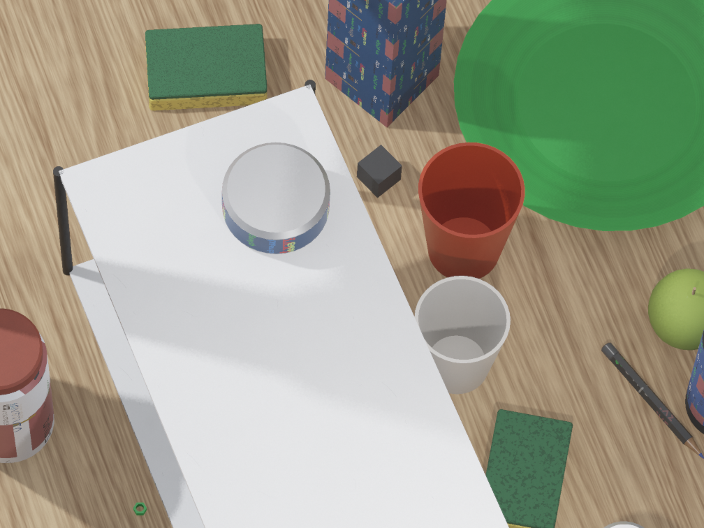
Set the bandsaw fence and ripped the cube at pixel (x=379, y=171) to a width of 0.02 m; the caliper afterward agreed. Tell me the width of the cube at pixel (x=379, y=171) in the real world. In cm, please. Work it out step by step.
Physical size = 2.0 cm (your figure)
So the width is 2.0 cm.
